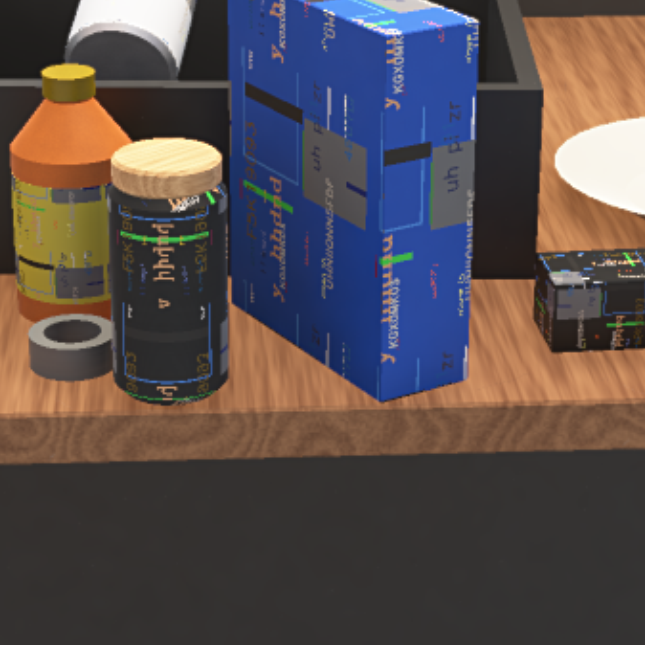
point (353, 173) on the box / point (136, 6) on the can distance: 31 centimetres.
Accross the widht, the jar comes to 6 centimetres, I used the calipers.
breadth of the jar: 6 centimetres.
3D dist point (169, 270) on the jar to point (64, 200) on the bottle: 12 centimetres.
